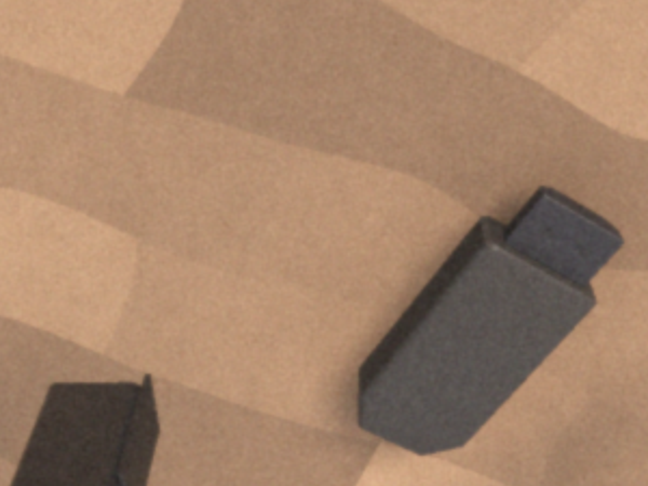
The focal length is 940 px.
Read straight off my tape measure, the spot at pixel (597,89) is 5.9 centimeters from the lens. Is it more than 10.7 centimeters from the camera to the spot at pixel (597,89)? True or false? false
